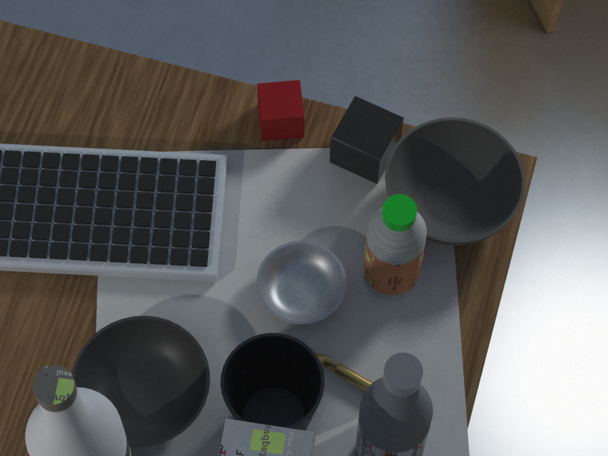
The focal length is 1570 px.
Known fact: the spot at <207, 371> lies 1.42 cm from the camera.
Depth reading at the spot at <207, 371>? That 1.42 cm doesn't fit this picture. I'd estimate 1.42 m.
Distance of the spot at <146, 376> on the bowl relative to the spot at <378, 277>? 0.23 m
